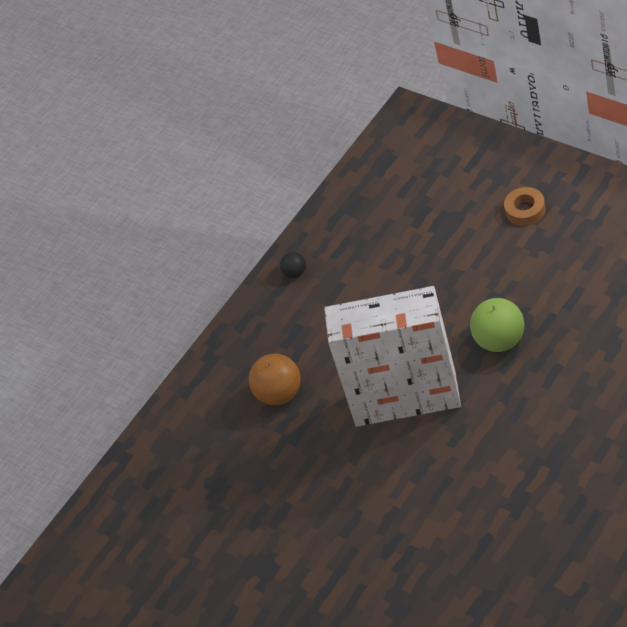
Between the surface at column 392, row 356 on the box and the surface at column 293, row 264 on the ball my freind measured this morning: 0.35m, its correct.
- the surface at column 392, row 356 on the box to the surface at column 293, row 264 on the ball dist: 0.35m.
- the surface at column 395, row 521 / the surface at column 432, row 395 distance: 0.19m.
